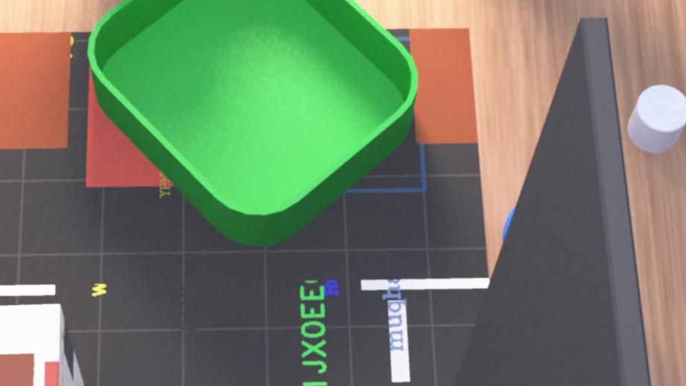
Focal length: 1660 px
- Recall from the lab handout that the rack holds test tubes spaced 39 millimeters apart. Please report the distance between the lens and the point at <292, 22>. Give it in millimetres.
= 1049
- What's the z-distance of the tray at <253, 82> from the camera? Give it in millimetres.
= 1029
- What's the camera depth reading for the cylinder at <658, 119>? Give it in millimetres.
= 1002
